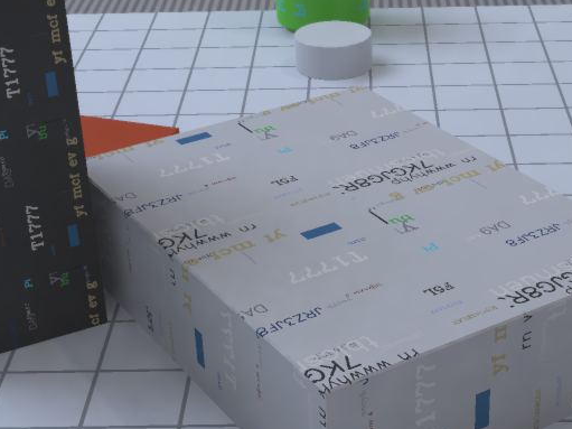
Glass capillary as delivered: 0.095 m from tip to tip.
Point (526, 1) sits 3.655 m from the camera.
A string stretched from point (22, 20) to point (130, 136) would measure 0.239 m.
